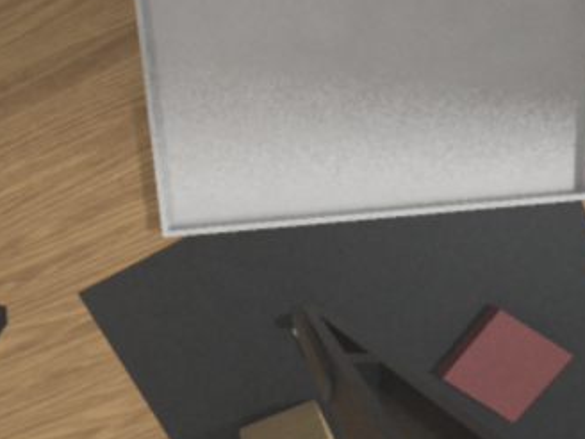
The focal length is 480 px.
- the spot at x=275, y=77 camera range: 11.9 in
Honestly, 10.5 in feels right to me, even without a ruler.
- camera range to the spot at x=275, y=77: 11.9 in
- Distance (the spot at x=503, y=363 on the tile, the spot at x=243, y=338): 7 in
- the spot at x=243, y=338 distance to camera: 13.9 in
